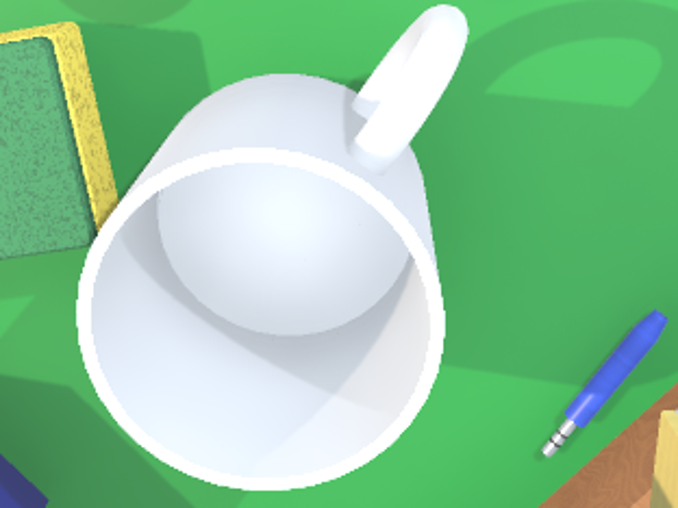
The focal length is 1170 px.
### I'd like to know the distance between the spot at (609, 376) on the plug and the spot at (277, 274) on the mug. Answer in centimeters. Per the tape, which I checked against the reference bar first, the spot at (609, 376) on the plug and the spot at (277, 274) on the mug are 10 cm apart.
Using the given value, 10 cm.

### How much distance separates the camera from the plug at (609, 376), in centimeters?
34.1 cm.

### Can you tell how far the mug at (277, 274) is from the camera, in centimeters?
33.7 cm from the camera.

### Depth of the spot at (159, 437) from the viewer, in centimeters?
Depth: 26.5 cm.

